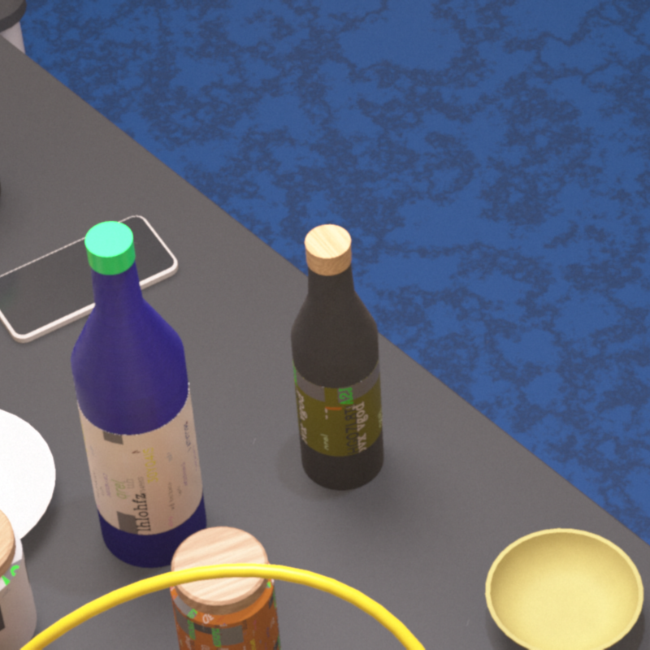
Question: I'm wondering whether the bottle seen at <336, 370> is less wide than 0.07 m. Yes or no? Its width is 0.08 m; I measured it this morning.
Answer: no

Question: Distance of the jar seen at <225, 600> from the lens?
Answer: 2.36 m

